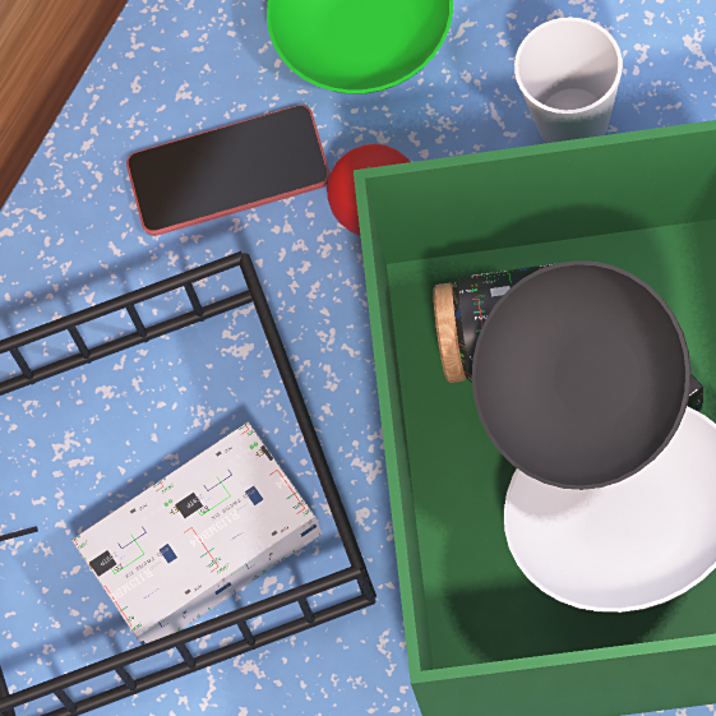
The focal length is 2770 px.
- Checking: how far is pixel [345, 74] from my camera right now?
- 2.31m.
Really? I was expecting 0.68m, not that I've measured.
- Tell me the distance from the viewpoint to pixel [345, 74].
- 2.31m.
